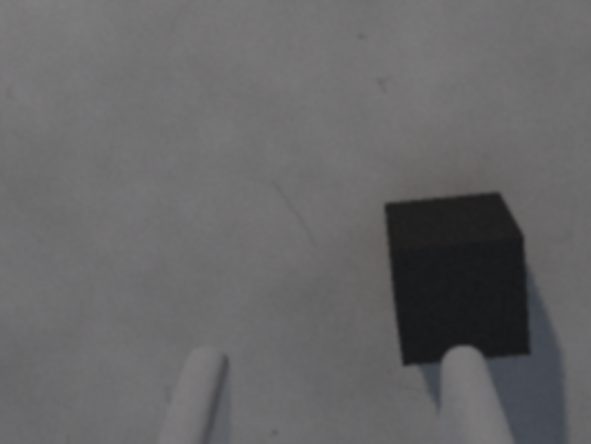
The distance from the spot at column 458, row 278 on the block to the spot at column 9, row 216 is 13.5 cm.
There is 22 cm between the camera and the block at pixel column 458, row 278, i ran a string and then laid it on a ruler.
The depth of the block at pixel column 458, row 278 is 22 cm.
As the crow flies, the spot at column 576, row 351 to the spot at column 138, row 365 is 13.7 cm.
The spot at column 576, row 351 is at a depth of 26.5 cm.
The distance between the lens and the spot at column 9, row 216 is 25.7 cm.
